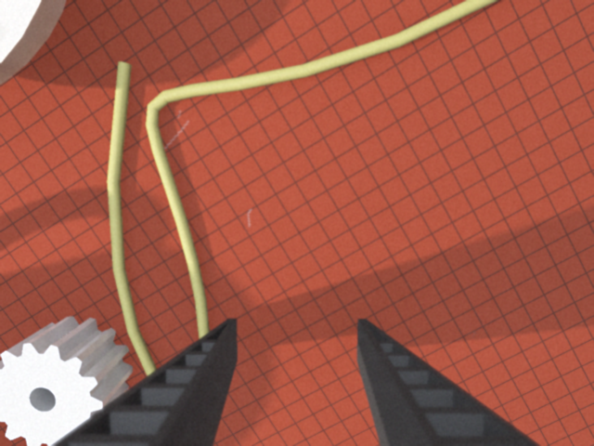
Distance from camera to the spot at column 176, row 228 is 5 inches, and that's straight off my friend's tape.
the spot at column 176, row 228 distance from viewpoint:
5 inches
